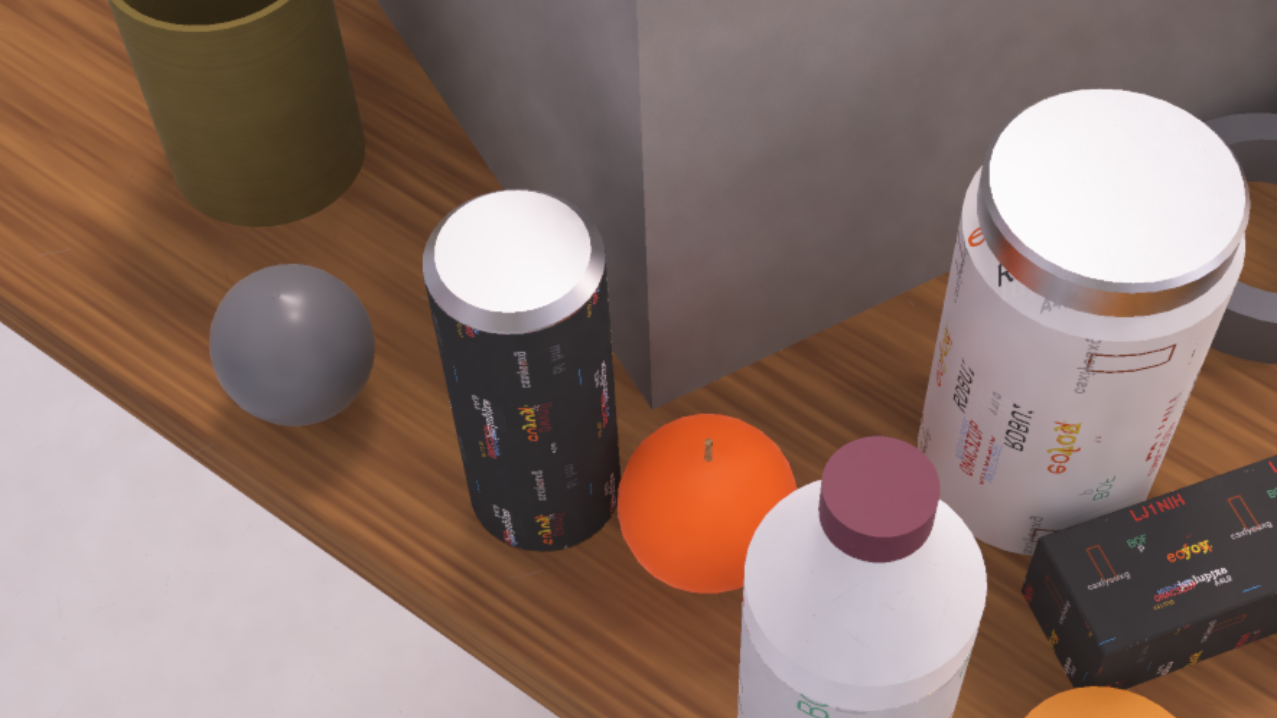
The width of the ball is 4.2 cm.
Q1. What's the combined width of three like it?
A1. 12.6 cm

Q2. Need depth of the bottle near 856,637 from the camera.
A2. 35.4 cm

